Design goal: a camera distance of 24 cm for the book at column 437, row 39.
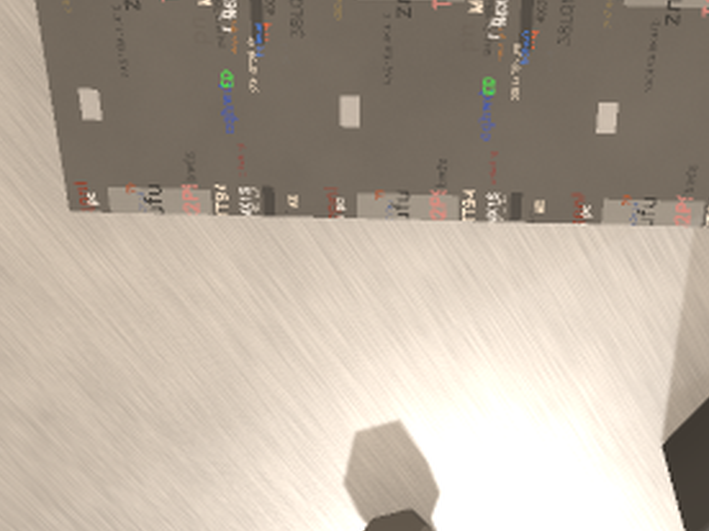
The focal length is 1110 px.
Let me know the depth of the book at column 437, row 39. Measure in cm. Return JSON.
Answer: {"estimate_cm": 28.6}
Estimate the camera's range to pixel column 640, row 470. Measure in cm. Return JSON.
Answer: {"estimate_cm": 35.4}
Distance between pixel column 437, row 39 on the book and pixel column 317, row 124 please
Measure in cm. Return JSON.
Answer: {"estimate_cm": 4}
